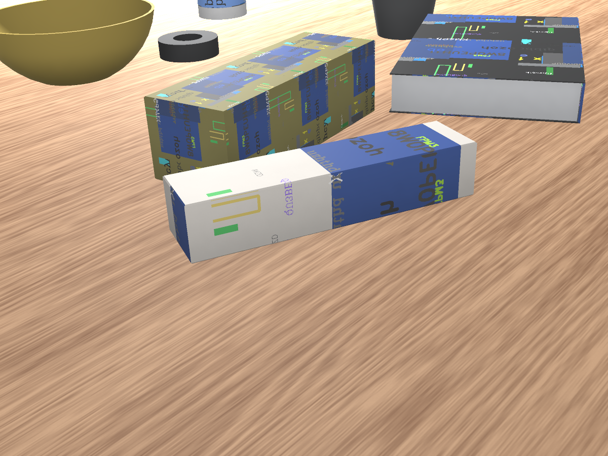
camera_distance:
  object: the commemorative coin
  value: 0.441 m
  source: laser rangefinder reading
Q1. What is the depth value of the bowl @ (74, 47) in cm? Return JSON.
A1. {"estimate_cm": 70.3}

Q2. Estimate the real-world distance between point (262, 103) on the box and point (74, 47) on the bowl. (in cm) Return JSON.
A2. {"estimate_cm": 27.2}

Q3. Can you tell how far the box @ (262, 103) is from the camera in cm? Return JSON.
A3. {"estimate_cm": 51.8}

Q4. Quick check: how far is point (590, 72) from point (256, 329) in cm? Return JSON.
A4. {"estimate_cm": 50.3}

